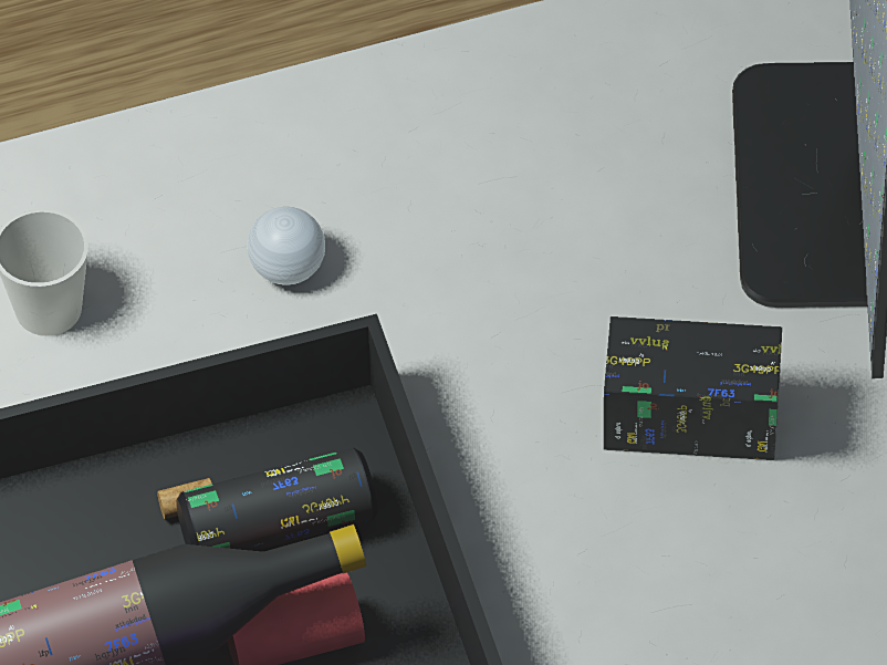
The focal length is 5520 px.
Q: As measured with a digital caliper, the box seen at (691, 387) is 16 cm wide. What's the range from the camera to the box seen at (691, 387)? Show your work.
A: True size ~ 16.0 cm (from the question)
Opposite edges: (605, 382), (777, 393)
Apparent size = sqrt((777 - 605)**2 + (393 - 382)**2) = 172 px
Distance from the camera = focal length * true size / apparent size = 5520 * 16.0 / 172 = 513.5 cm
